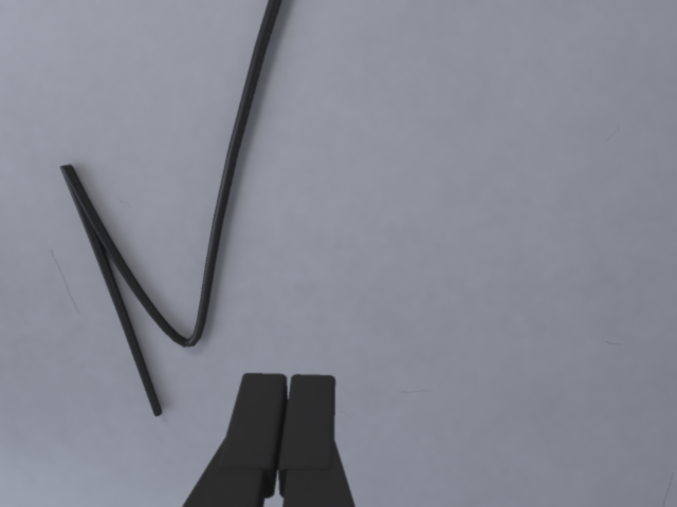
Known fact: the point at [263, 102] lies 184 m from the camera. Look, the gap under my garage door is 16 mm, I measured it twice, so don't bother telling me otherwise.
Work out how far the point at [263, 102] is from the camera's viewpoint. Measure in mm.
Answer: That 184 m doesn't fit this picture. I'd estimate 184 mm.
